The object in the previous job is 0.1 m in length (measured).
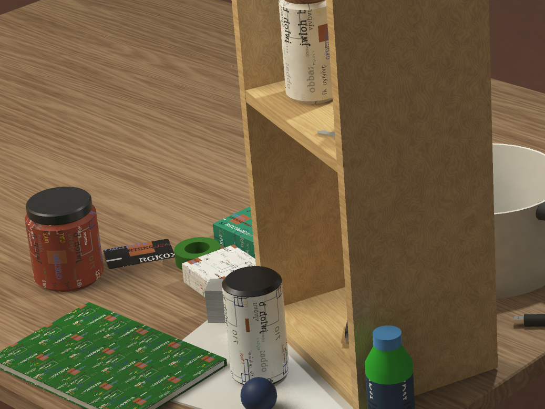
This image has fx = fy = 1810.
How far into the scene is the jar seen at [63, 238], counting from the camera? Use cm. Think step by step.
Physical span ≈ 13.1 cm
Edge pixels: (56, 187), (71, 290)
Apparent span = √((71 - 56)² + (290 - 187)²) = 104 px
Depth = focal length × physical span / apparent span = 1810 × 13.1 / 104 = 228.0 cm
